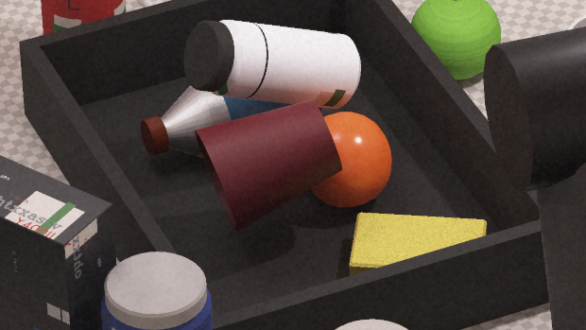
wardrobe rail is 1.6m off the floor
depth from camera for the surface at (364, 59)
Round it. 3.3m.
